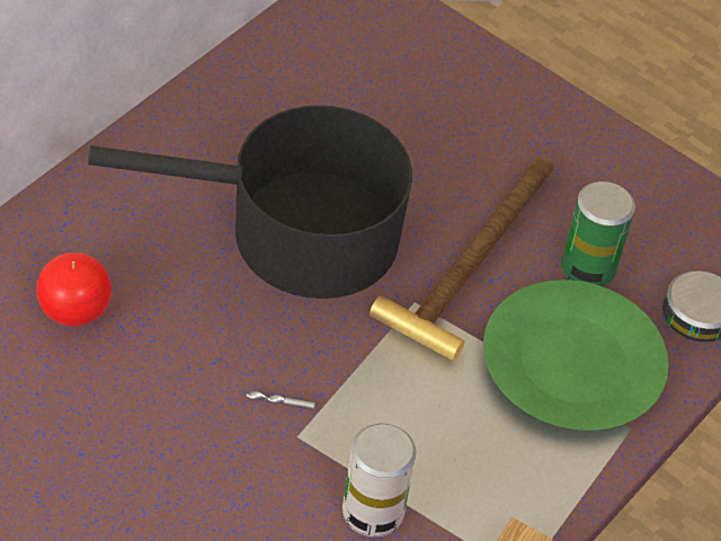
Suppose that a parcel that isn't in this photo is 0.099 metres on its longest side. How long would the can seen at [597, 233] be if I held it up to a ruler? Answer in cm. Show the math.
Distance ≈ 228.7 cm
Endpoints: (585, 281), (612, 182)
Size in the image = √((612 − 585)² + (281 − 182)²) = 103 px
Focal length ≈ 1980 px
Actual size = distance × size in the image ÷ focal length = 228.7 × 103 ÷ 1980 = 11.9 cm
